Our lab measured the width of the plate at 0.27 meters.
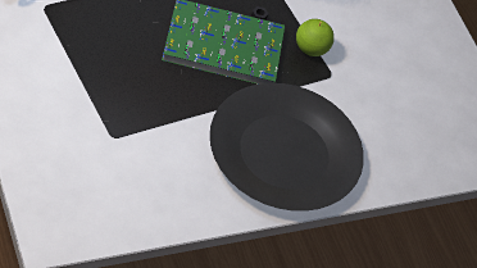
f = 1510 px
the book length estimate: 0.2 meters.
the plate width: 0.27 meters.
